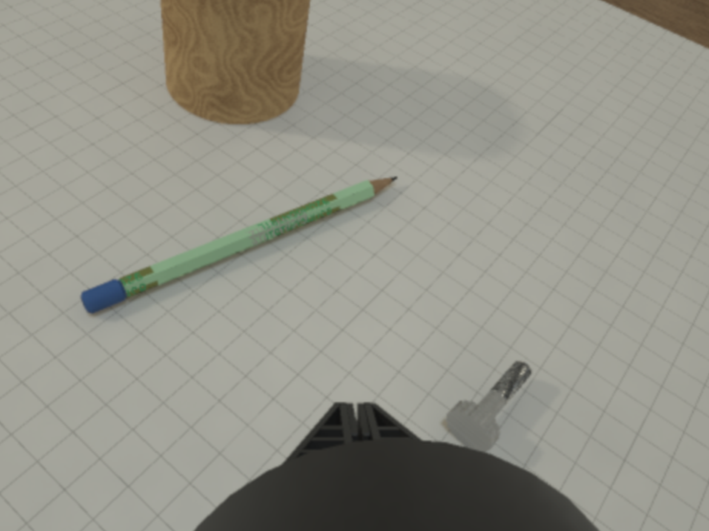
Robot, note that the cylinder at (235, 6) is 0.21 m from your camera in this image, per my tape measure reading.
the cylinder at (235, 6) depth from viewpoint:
0.21 m
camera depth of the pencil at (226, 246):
0.2 m
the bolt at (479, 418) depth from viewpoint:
0.168 m
